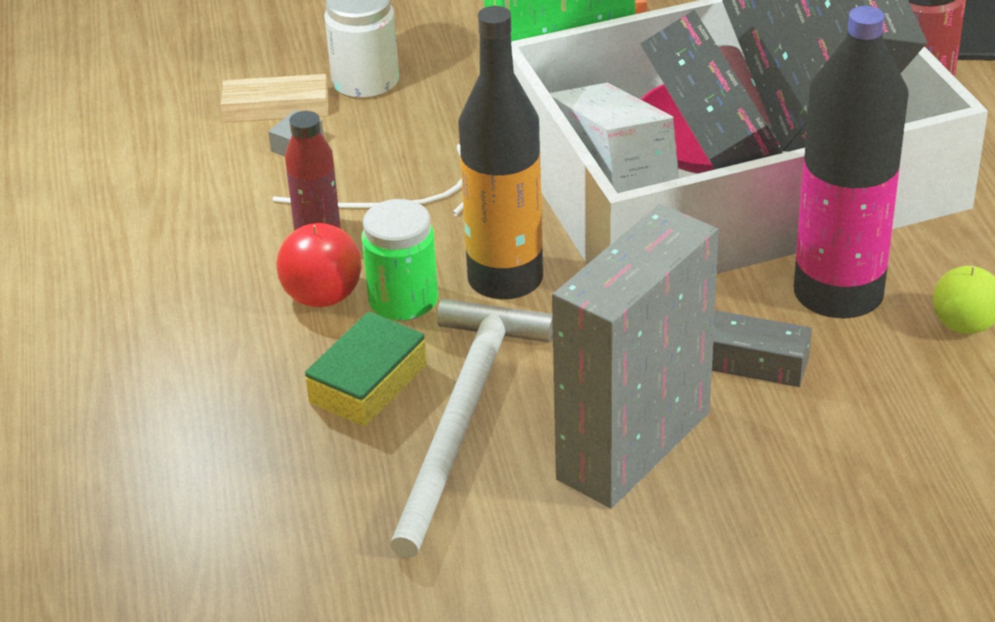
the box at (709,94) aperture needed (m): 0.06
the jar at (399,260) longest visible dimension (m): 0.12
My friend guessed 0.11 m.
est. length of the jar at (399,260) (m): 0.12
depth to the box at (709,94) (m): 1.88
